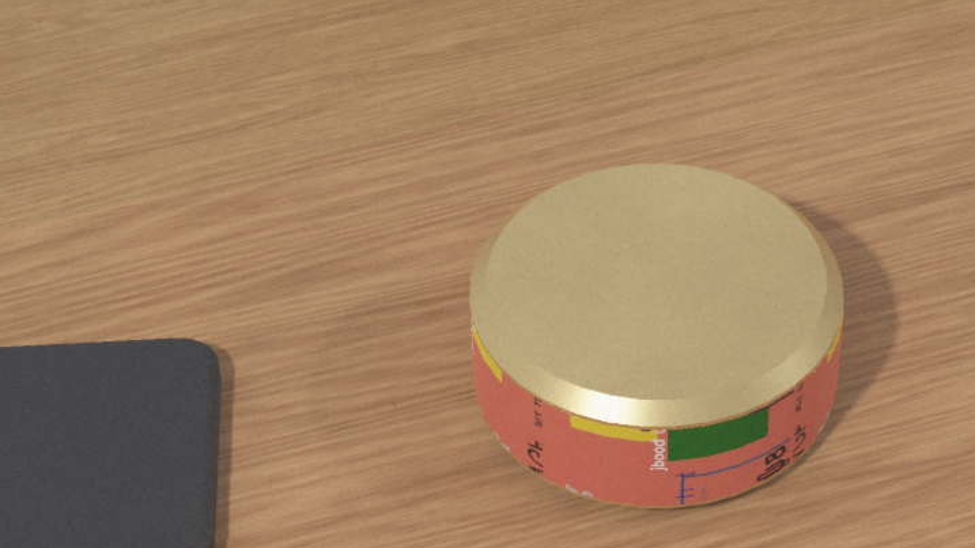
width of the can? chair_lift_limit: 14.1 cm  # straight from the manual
8.2 cm

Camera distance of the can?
58.6 cm

